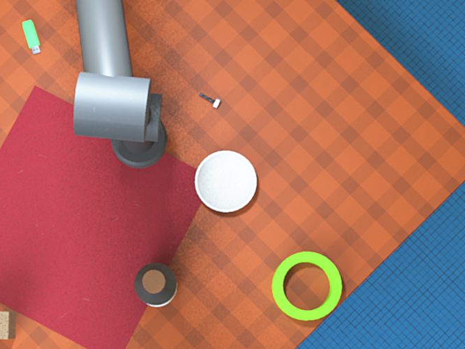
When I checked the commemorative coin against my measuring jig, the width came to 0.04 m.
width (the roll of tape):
0.1 m
